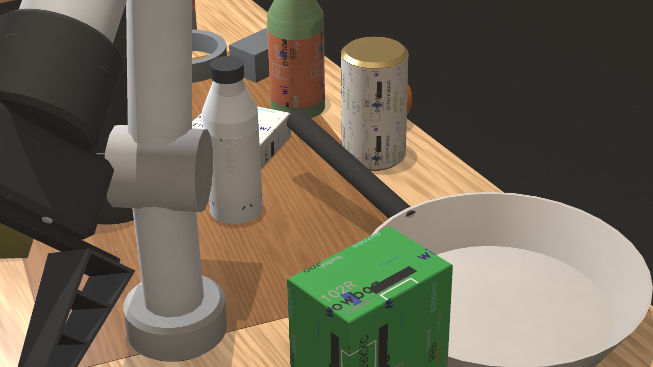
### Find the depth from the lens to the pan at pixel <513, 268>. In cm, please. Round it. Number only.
104

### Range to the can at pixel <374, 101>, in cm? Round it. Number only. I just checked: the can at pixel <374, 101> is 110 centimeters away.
110

